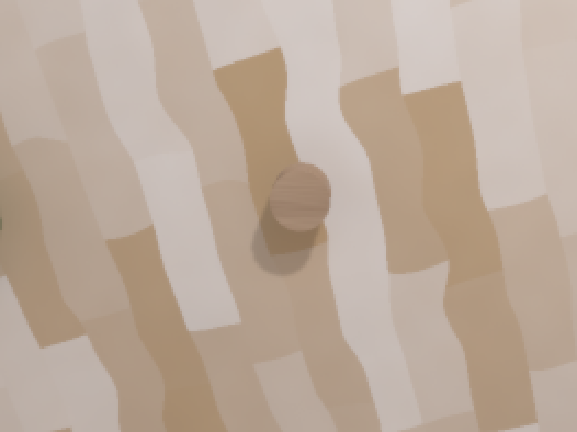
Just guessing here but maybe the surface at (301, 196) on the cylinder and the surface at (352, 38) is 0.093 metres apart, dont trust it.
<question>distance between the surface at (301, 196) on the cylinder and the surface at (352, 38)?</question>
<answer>Measured point to point, the surface at (301, 196) on the cylinder and the surface at (352, 38) are 0.073 metres apart.</answer>
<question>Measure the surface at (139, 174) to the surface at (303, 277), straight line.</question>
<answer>The distance from the surface at (139, 174) to the surface at (303, 277) is 0.093 metres.</answer>
